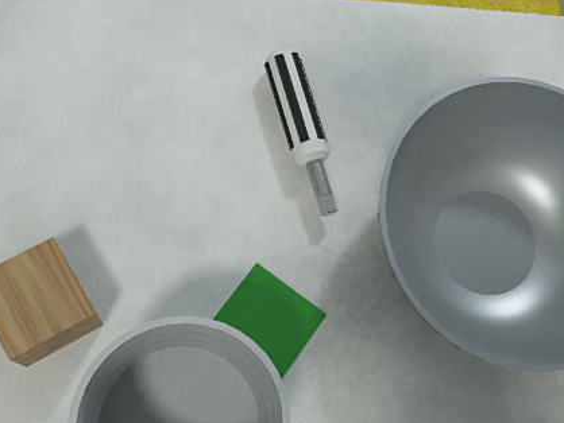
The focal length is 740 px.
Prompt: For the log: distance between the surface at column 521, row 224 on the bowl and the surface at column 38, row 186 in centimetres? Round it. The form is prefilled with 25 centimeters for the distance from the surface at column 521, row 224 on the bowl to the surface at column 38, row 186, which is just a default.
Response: 27

